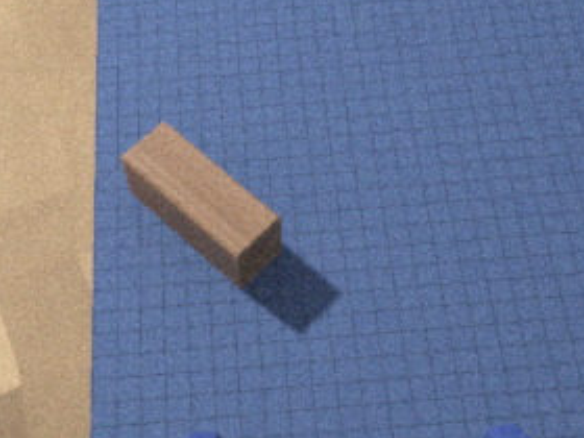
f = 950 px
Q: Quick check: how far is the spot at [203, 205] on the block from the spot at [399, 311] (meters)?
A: about 0.081 m
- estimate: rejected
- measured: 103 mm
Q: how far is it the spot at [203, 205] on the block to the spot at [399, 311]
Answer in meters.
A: 0.103 m
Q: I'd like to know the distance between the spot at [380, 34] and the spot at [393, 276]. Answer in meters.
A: about 0.144 m
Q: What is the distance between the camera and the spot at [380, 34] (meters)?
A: about 0.518 m
